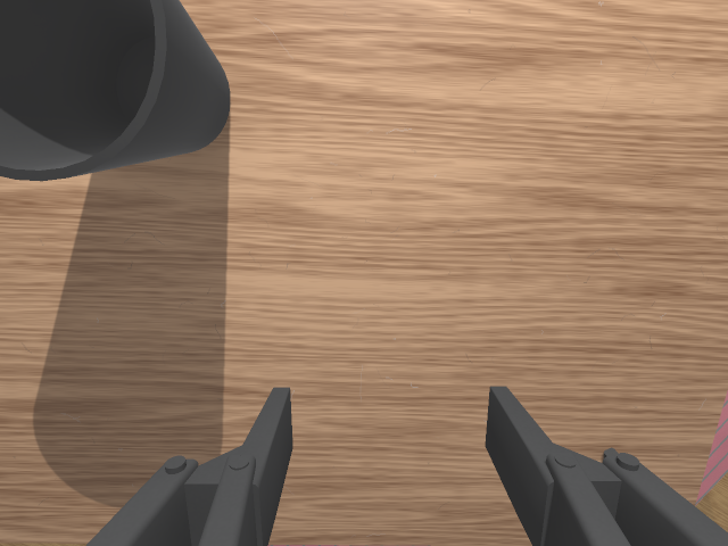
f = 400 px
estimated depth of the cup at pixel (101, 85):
19.1 centimetres
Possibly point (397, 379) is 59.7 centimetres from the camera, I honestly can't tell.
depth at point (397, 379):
24.8 centimetres
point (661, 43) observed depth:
20.6 centimetres
